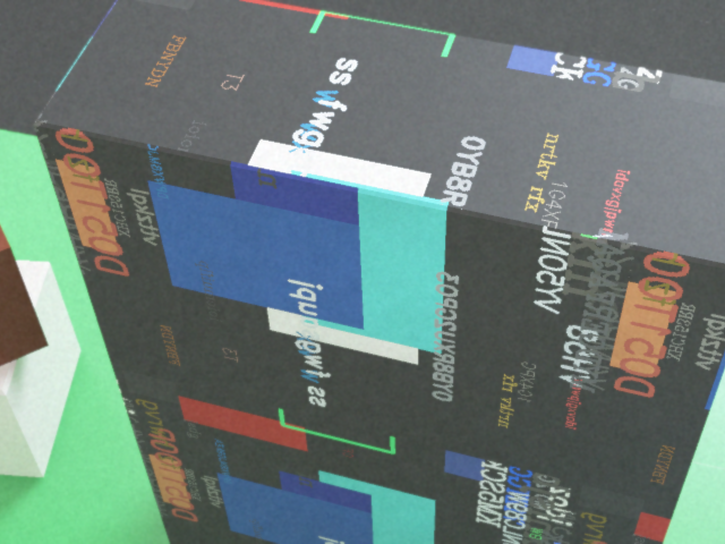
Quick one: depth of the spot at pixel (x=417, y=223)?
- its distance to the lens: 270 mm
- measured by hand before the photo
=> Measured from the camera, the spot at pixel (x=417, y=223) is 270 mm away.
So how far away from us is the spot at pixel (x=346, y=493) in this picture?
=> The depth of the spot at pixel (x=346, y=493) is 377 mm.
